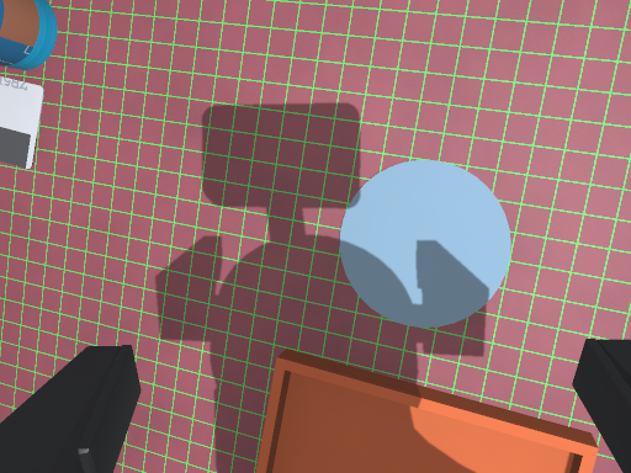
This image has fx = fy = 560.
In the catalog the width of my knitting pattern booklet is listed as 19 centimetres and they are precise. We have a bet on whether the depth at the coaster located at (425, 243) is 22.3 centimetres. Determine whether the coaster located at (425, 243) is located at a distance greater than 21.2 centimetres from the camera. yep
